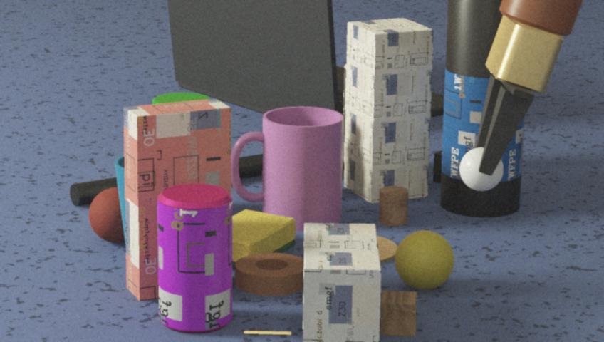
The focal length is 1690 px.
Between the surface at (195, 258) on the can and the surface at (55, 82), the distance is 0.99 meters.
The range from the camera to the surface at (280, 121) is 1.82 meters.
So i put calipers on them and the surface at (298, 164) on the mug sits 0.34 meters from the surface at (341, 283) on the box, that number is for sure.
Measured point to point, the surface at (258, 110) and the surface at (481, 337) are 0.83 meters apart.
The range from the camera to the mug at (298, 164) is 1.78 meters.
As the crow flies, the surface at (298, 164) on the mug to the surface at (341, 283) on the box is 0.34 meters.
